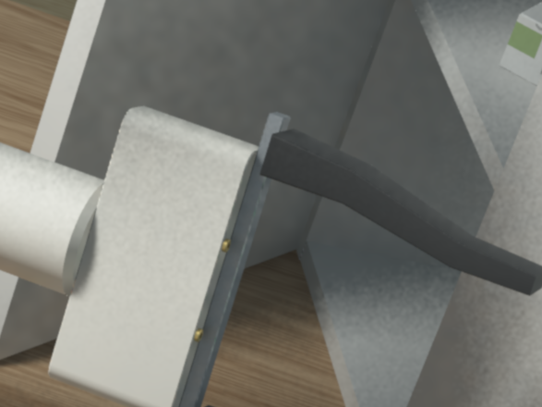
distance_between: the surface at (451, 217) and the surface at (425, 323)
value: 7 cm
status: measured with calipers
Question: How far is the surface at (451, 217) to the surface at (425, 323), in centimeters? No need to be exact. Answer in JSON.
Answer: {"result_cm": 7}

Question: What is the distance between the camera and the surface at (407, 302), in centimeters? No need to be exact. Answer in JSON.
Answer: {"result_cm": 140}

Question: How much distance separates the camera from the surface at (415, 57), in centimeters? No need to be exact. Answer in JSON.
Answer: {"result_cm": 137}

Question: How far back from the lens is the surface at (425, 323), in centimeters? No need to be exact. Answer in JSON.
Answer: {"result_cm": 139}

